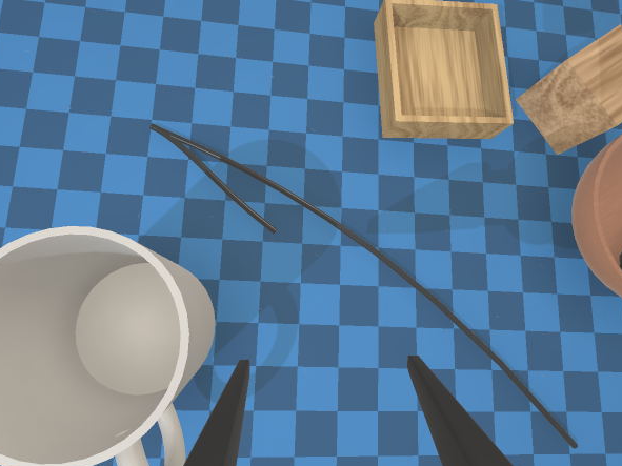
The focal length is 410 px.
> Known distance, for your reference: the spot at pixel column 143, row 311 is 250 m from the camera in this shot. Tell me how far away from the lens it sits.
250 m can't be right. It looks like about 248mm.
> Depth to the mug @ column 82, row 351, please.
240mm
